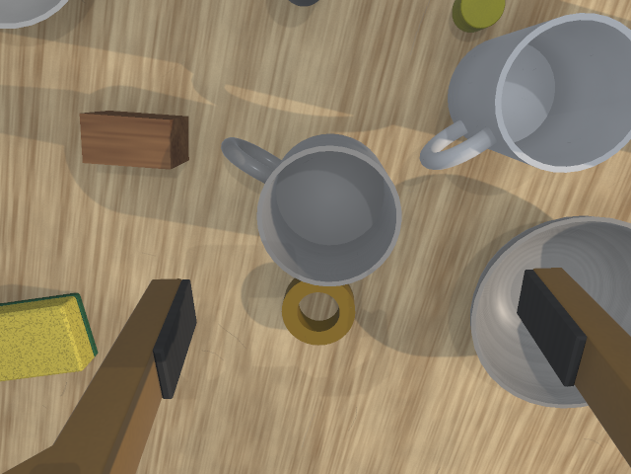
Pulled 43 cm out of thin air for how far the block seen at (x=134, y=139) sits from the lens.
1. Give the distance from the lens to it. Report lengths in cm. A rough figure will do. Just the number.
32
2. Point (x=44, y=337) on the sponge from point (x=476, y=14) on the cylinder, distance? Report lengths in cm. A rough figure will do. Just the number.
38
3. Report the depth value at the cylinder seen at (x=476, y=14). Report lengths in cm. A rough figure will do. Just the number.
31
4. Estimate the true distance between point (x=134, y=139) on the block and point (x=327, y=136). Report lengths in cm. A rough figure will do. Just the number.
12
